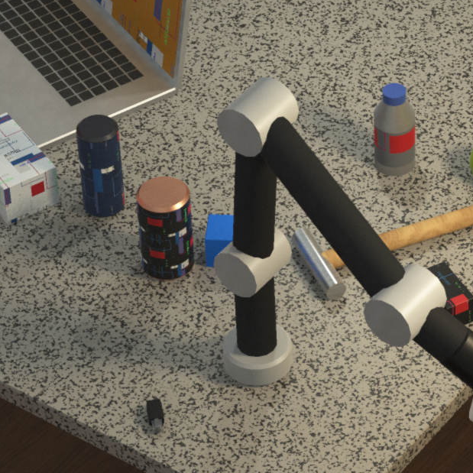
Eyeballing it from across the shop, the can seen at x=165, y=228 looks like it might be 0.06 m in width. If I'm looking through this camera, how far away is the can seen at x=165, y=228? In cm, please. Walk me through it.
Physical size: about 6.5 cm
Edges: (139, 230), (191, 226)
Size in the image = sqrt((191 - 139)^2 + (230 - 226)^2) = 52 px
Focal length: about 3130 px
Distance from the camera = focal length * physical size / size in the image = 3130 * 6.5 / 52 = 391.2 cm
